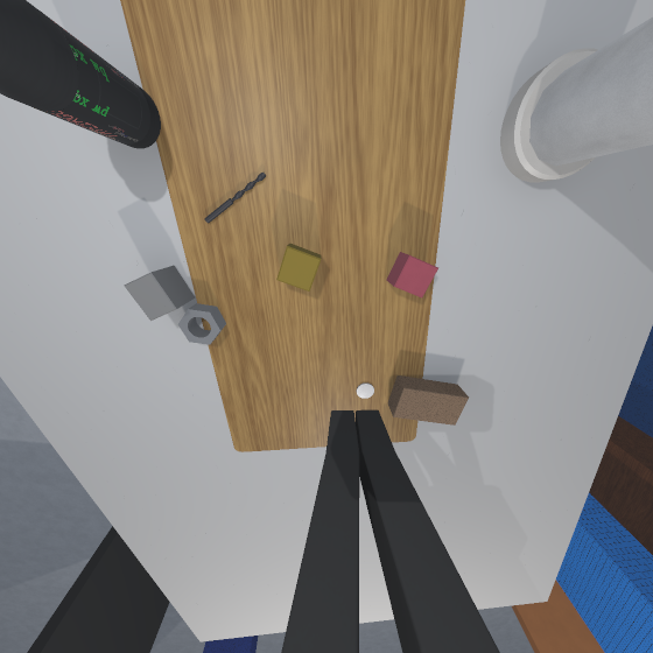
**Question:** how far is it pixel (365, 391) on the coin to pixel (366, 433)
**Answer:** About 24.5 cm

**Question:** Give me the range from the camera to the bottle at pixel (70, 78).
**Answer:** About 14.2 cm

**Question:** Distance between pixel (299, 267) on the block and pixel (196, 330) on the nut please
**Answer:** About 14.2 cm

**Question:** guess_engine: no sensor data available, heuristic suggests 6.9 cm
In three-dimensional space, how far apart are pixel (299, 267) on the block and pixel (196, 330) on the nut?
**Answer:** About 14.2 cm

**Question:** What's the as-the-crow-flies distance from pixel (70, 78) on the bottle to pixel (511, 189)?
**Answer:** About 34.4 cm

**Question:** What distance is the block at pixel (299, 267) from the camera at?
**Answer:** About 23.9 cm

